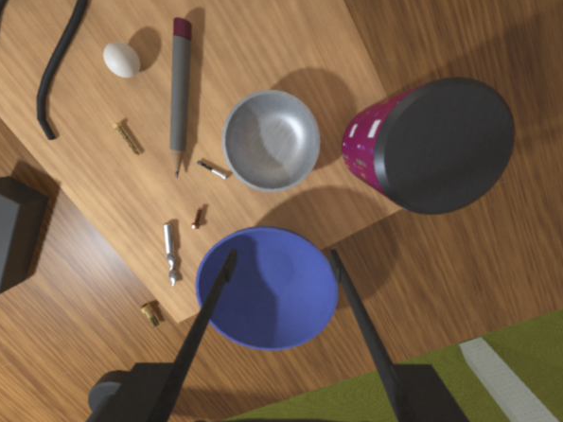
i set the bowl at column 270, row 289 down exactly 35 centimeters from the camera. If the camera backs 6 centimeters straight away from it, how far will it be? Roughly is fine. 41 centimeters
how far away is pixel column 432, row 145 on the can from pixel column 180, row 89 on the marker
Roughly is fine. 25 centimeters
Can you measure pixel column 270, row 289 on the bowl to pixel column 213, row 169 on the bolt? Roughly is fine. 19 centimeters
